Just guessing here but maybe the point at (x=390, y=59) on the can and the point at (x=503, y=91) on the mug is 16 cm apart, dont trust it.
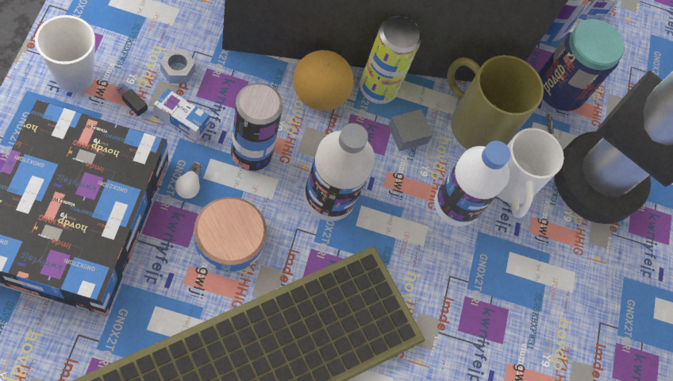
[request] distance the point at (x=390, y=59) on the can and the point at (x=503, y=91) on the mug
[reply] 18.7 cm.
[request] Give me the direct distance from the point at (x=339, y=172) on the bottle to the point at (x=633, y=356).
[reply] 44.4 cm.
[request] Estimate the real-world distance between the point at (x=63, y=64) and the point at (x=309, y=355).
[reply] 44.2 cm.
